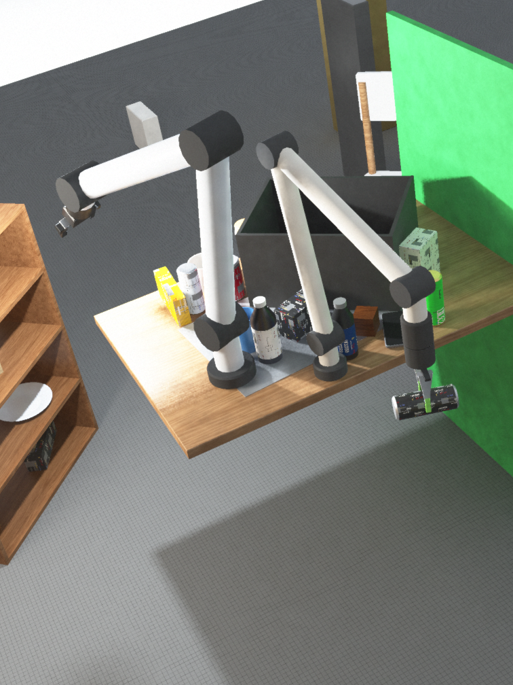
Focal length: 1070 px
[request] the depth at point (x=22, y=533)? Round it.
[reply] It's roughly 11 ft from the lens.
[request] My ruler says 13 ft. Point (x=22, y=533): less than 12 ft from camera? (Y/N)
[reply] N
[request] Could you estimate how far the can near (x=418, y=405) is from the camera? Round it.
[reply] The camera is 9 ft from the can near (x=418, y=405).
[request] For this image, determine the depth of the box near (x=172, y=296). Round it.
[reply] The camera is 11 ft from the box near (x=172, y=296).
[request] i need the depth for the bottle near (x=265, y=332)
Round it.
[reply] That's 10 ft.
